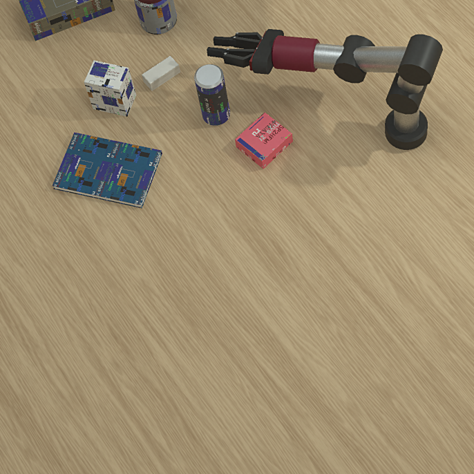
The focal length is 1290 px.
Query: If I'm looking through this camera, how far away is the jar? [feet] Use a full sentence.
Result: The range from the camera to the jar is 8 feet.
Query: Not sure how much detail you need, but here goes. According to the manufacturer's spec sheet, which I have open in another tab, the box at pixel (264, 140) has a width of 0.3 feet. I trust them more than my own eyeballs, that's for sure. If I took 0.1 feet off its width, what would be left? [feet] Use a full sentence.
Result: That comes to 0.2 feet.
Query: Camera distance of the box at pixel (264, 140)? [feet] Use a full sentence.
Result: Relative to the camera, the box at pixel (264, 140) sits at a depth of 8.5 feet.
